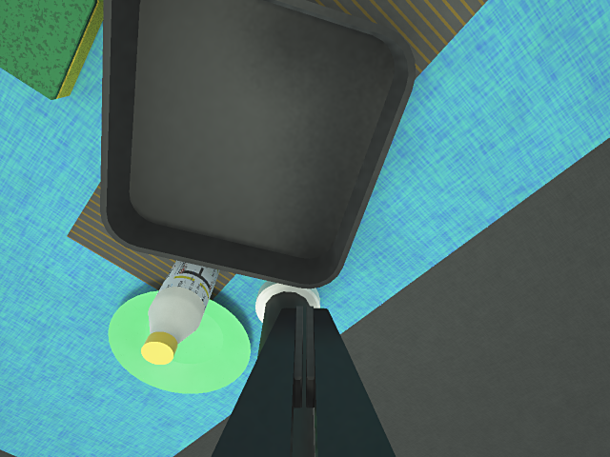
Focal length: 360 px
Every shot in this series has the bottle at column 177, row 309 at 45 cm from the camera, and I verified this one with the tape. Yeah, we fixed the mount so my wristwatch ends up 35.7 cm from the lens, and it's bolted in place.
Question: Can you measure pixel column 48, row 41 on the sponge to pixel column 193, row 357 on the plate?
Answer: Straight line: 54.8 cm.

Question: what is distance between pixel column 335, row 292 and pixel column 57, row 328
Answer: Straight line: 51.7 cm.

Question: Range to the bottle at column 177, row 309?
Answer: The camera is 45 cm from the bottle at column 177, row 309.

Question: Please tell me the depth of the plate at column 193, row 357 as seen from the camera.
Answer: 69.8 cm.

